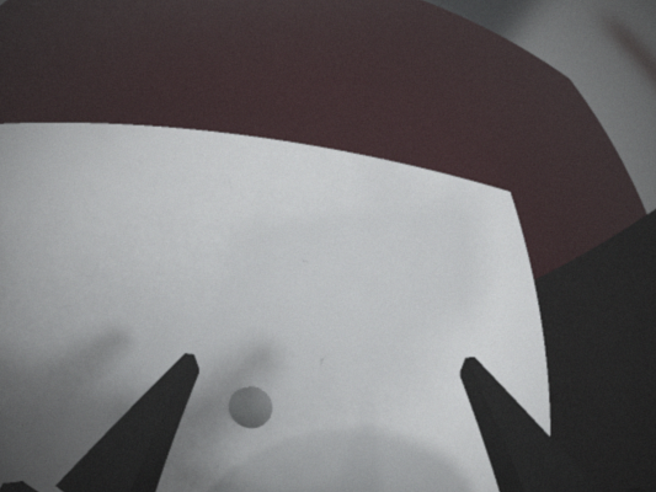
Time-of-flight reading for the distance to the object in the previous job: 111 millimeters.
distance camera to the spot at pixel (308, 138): 1478 millimeters.
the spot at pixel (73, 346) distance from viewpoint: 135 millimeters.
